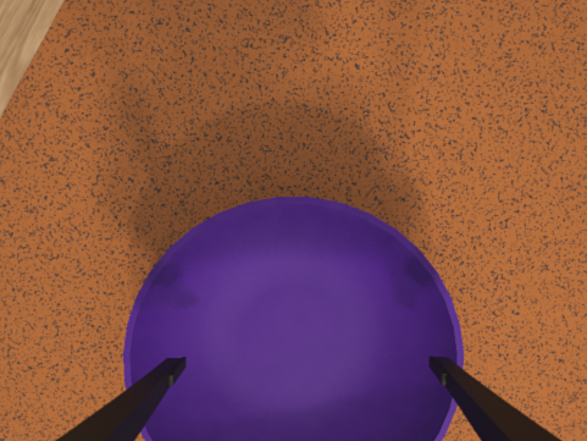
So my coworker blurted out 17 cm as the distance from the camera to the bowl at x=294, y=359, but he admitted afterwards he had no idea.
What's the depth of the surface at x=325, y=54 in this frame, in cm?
18.7 cm
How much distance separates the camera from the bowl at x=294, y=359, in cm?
18.9 cm
